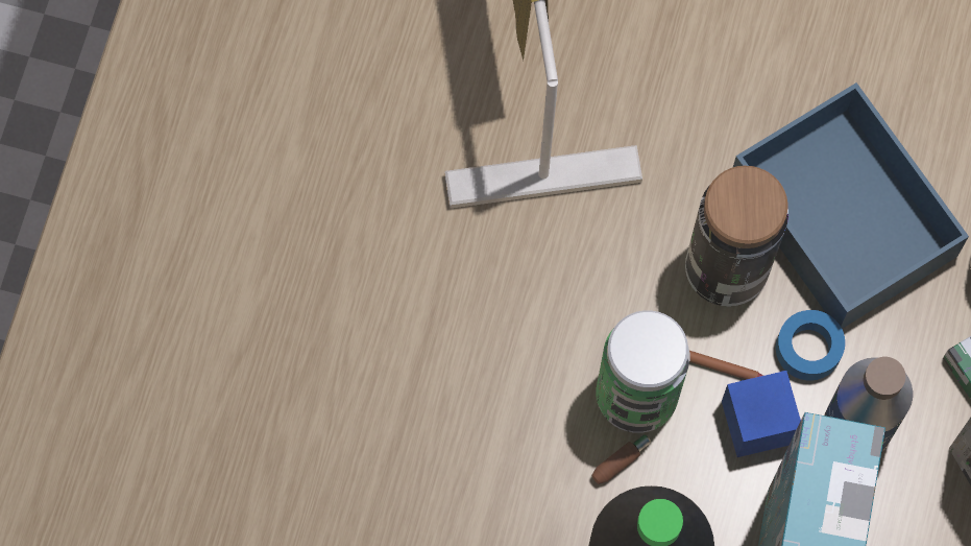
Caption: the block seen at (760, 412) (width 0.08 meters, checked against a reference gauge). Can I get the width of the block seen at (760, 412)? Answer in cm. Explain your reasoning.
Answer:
Actual span ~ 8.0 cm (from the question)
So the width is 8.0 cm.
